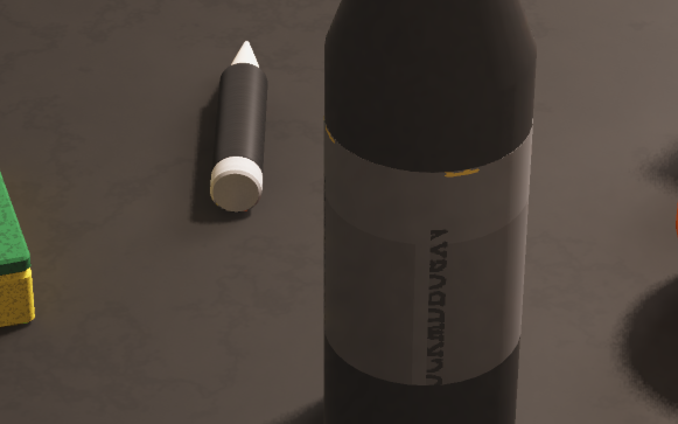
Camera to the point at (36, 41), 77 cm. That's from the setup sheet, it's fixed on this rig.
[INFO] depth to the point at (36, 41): 77 cm
